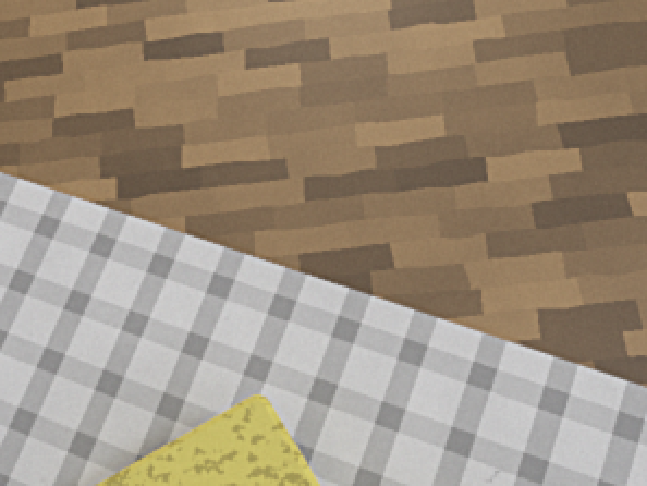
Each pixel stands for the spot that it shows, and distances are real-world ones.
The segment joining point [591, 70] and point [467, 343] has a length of 10.5 centimeters.
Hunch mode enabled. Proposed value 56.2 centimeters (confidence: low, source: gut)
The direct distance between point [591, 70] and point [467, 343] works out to 10.5 centimeters.
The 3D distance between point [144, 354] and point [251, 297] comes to 3.9 centimeters.
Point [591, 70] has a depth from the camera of 29.7 centimeters.
